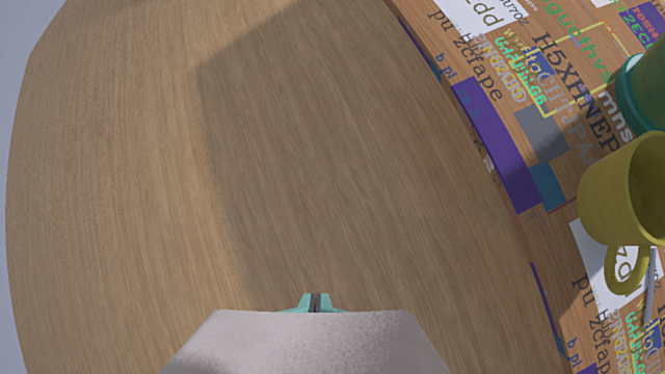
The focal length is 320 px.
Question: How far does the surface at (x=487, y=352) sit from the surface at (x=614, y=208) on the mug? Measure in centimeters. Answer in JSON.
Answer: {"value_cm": 78.2}

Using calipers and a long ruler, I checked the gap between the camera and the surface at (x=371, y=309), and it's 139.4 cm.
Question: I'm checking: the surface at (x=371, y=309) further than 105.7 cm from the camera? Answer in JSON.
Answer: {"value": true}

